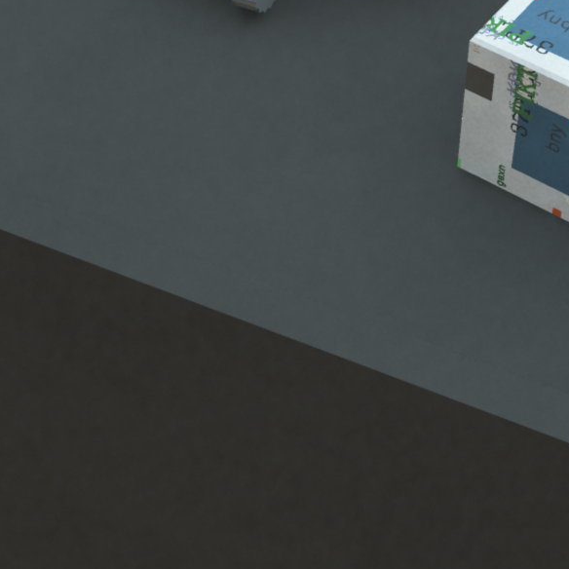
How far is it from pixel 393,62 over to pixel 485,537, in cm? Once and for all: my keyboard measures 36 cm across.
11 cm.
